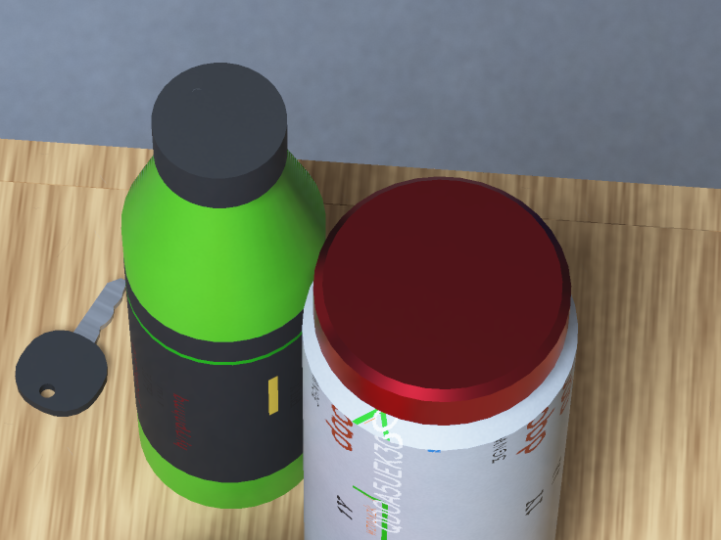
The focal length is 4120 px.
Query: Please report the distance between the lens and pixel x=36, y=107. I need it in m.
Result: Pixel x=36, y=107 sits 2.22 metres from the camera.
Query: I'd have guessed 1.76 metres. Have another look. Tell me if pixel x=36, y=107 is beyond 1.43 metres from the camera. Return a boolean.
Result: True
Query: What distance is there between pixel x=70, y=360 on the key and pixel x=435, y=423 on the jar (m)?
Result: A string stretched from pixel x=70, y=360 on the key to pixel x=435, y=423 on the jar would measure 0.18 metres.
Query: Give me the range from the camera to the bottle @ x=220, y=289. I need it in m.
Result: The bottle @ x=220, y=289 is at a depth of 0.93 metres.
